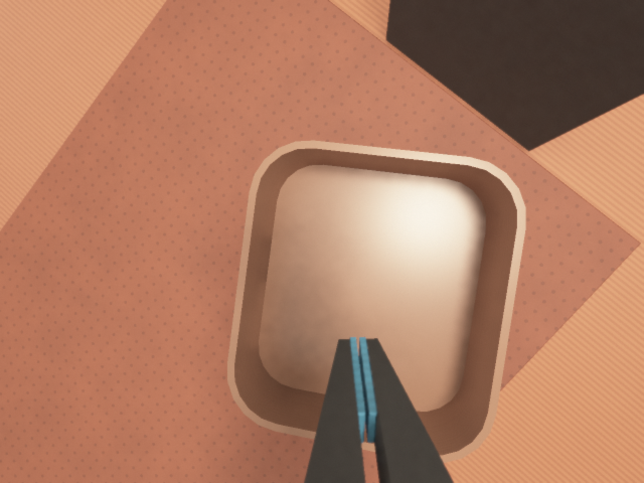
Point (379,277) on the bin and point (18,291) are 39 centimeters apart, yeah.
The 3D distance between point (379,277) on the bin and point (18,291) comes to 39 centimeters.
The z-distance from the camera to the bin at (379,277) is 33.3 centimeters.
